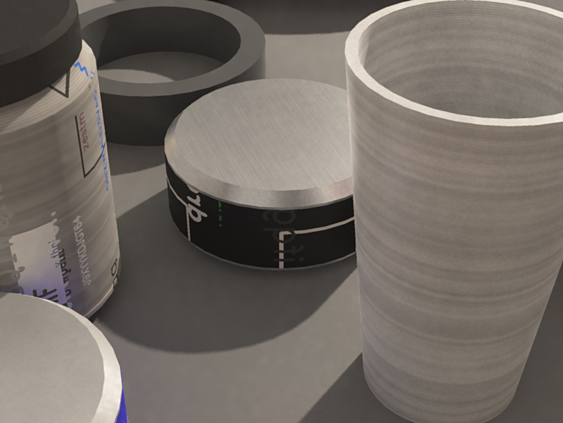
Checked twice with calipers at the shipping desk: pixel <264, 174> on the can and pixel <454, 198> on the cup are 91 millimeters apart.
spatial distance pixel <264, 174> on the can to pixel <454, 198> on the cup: 91 millimeters
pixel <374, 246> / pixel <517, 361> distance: 46 millimeters
